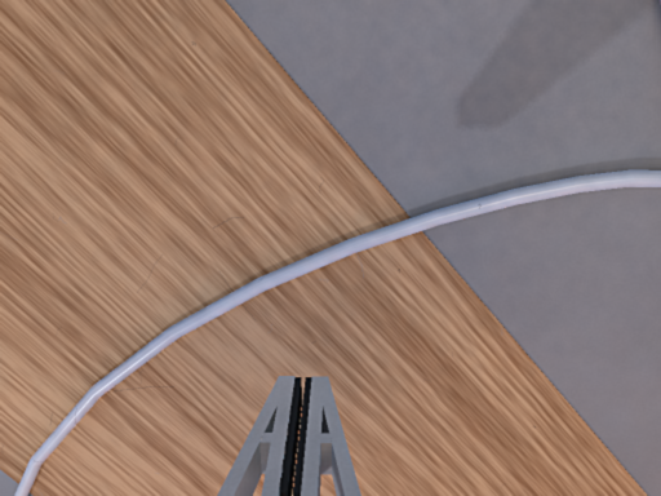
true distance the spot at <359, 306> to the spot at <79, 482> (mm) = 153
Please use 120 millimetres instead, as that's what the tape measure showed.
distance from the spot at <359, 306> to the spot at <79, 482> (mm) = 120
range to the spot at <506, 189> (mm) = 151
